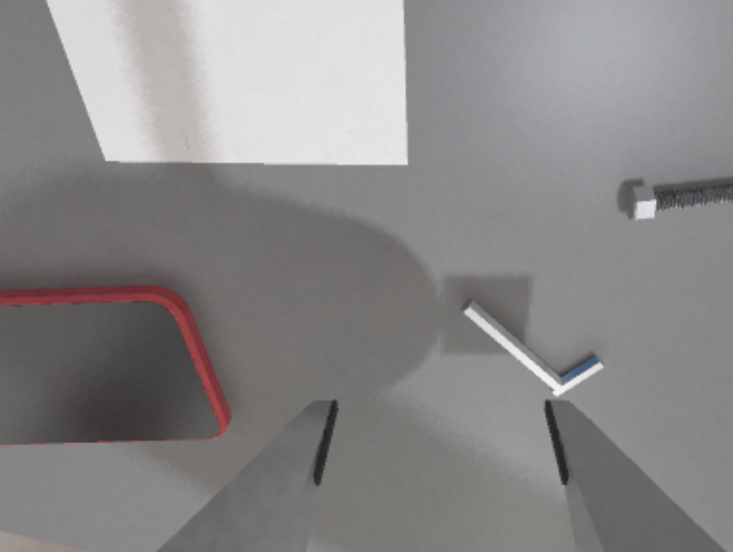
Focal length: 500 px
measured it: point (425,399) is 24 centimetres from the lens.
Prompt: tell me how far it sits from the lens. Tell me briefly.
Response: It's 24 centimetres away.

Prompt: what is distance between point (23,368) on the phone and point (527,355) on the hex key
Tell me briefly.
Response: 22.1 centimetres

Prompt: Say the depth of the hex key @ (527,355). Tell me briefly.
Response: The camera is 21.1 centimetres from the hex key @ (527,355).

